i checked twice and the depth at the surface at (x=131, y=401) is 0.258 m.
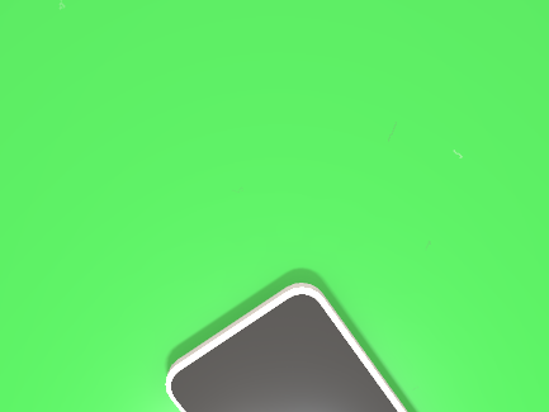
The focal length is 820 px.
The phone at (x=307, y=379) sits 0.249 m from the camera.
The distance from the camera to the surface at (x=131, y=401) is 0.258 m.
